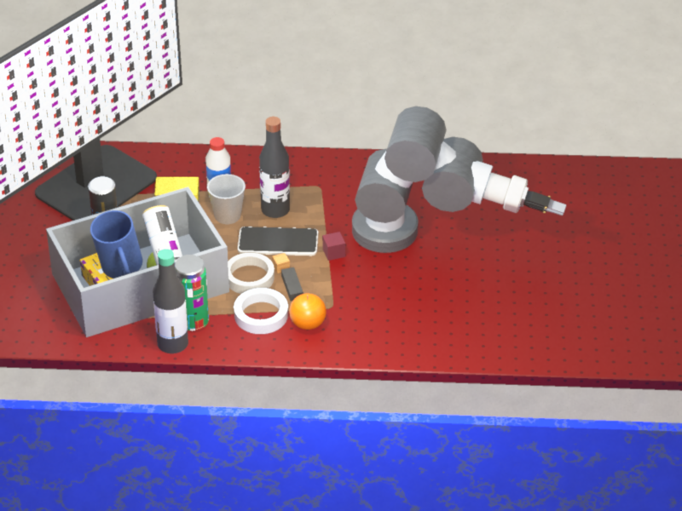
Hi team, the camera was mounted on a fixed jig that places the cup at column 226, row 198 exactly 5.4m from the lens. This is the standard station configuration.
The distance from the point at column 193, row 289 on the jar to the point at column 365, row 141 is 2.61m.
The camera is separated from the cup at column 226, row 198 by 5.4m.
